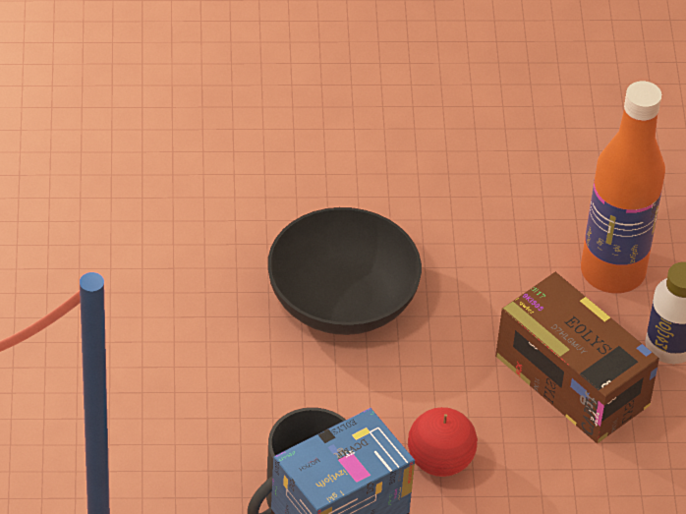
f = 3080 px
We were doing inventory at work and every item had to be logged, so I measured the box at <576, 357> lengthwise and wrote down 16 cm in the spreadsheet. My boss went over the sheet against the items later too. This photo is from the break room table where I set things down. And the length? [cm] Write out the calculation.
Actual size ≈ 16.0 cm (given)
So the length is 16.0 cm.
